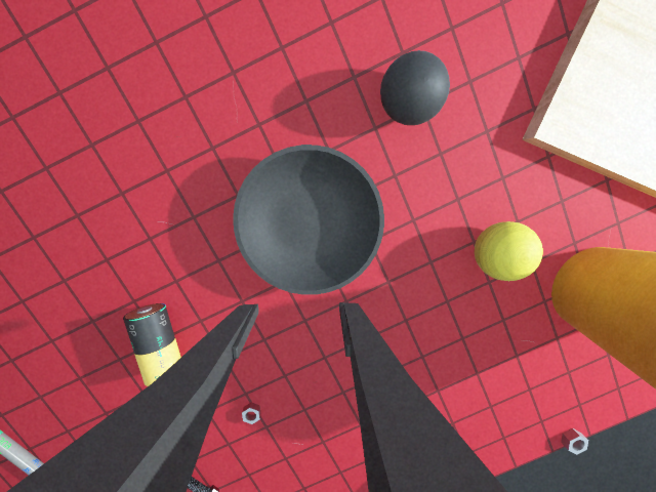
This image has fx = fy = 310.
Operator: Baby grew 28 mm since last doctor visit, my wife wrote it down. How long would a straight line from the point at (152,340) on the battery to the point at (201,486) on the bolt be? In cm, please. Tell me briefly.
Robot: 14.1 cm
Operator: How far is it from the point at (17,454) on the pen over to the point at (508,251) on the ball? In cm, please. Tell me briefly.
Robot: Around 38.3 cm.
